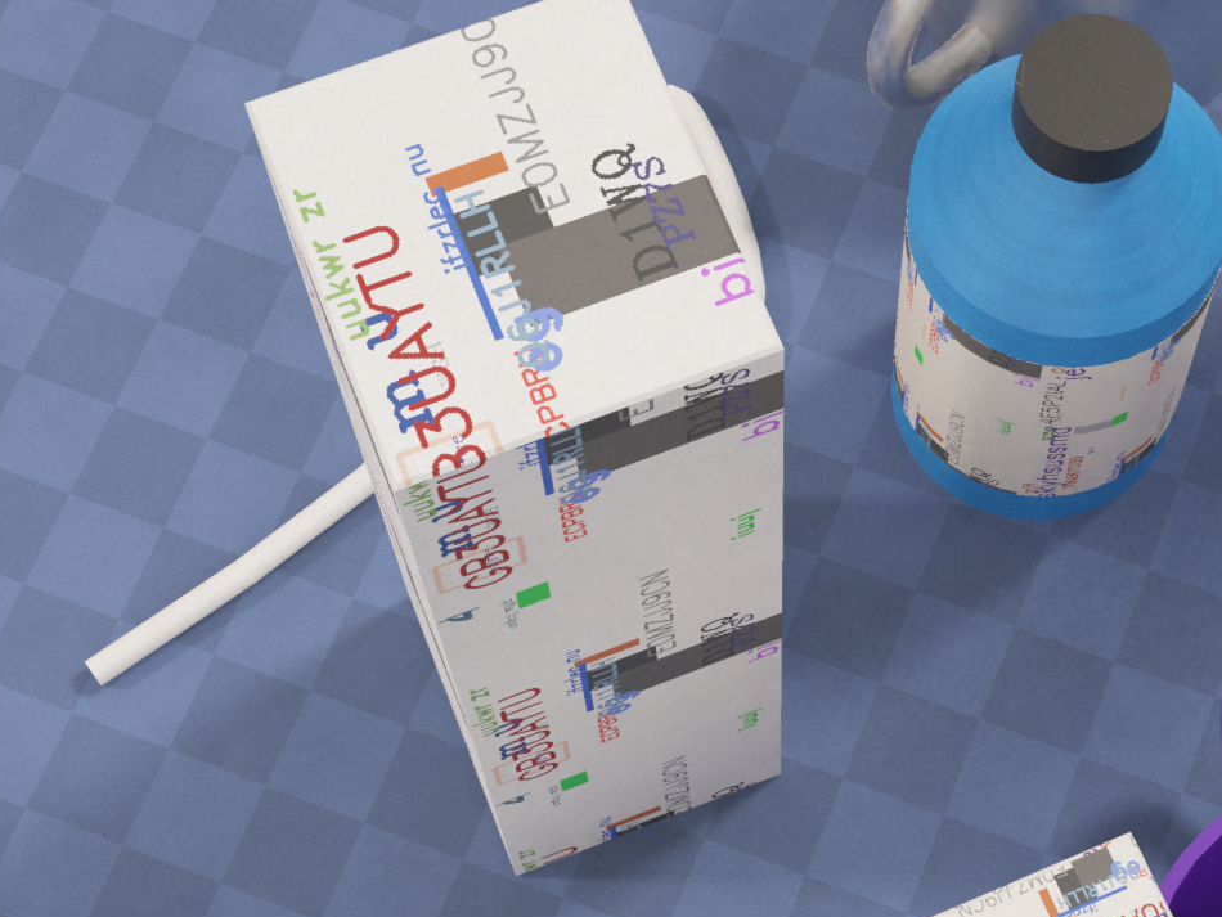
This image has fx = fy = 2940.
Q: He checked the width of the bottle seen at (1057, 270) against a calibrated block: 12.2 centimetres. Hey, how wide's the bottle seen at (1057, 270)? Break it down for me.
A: Real size = 12.2 cm (as stated)
No estimate is needed, so the answer is 12.2 cm.
